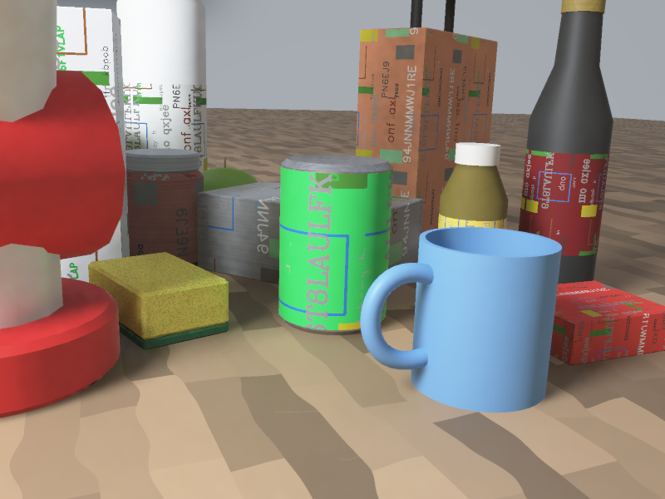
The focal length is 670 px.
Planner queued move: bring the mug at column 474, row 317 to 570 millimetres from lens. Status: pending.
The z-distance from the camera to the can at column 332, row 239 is 417 millimetres.
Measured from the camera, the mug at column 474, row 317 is 328 millimetres away.
